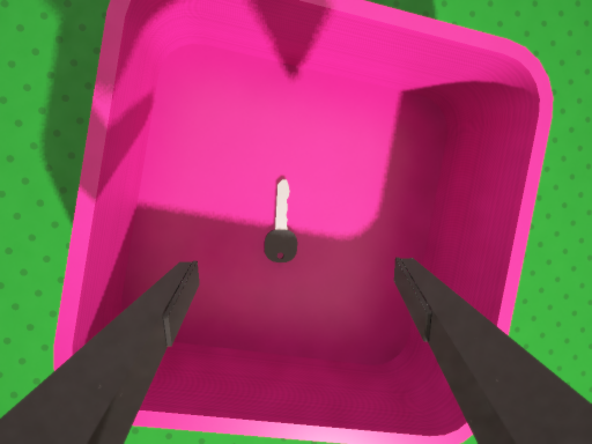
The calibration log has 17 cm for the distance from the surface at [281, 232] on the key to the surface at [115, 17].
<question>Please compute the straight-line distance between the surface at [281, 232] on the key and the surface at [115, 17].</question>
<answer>Straight line: 17 cm.</answer>
